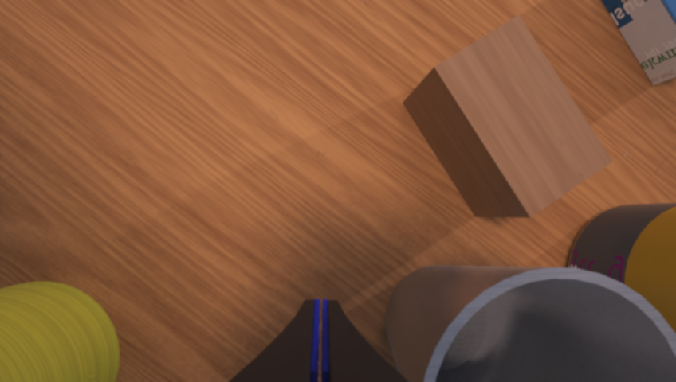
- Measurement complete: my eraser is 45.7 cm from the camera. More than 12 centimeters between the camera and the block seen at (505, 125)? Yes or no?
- yes
